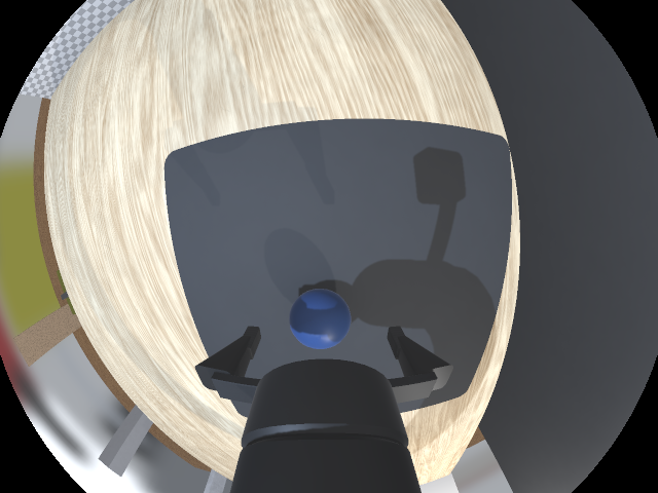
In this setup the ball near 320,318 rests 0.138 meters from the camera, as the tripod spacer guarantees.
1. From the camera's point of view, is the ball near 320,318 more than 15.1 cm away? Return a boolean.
False
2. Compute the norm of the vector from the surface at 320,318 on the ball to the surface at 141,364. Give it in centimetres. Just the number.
33.4
